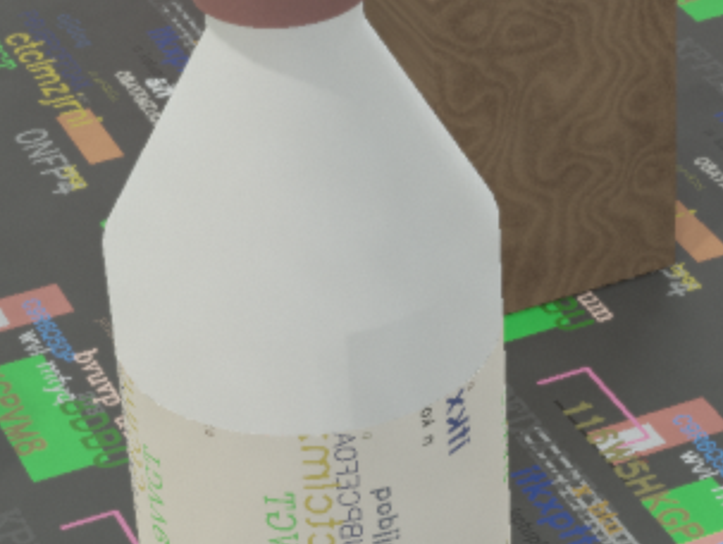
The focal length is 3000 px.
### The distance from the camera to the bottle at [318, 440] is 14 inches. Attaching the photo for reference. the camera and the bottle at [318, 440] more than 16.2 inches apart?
no

